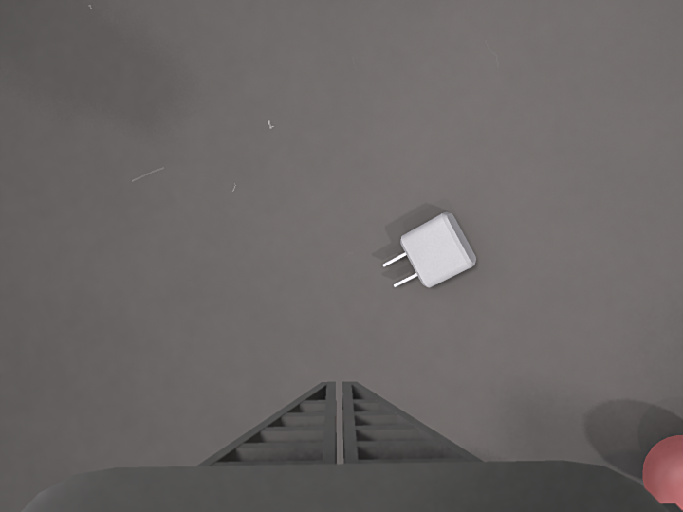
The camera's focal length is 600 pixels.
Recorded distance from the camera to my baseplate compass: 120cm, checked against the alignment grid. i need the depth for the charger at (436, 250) 31.5cm
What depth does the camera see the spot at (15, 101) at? 45.6cm
